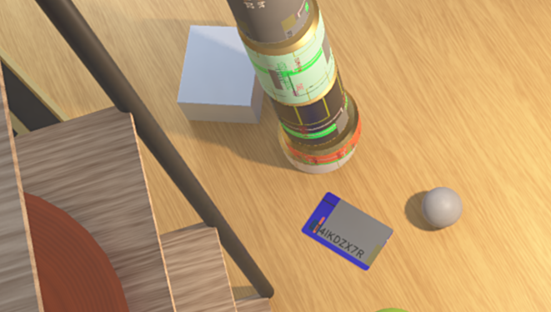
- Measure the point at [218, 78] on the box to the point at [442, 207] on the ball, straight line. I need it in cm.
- 28.7cm.
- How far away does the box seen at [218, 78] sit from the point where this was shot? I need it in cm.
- 122.7cm.
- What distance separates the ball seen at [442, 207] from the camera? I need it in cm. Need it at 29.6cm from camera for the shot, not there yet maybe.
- 113.5cm.
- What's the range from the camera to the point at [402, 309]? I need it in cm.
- 110.2cm.
